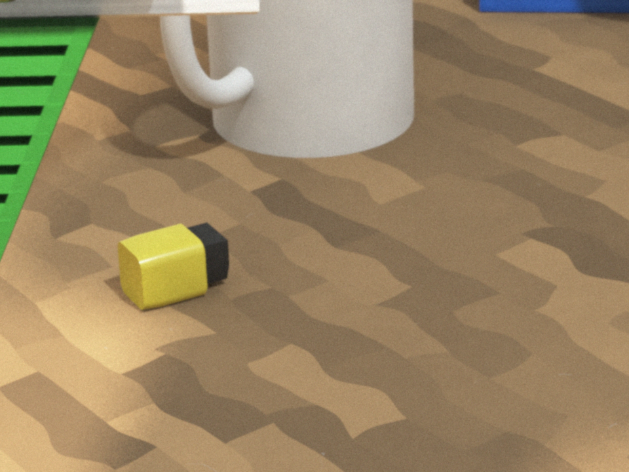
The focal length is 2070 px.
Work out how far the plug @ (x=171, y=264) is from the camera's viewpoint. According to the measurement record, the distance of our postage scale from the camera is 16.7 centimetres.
63.5 centimetres.
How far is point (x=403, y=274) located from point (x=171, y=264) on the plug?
I get 7.5 centimetres.
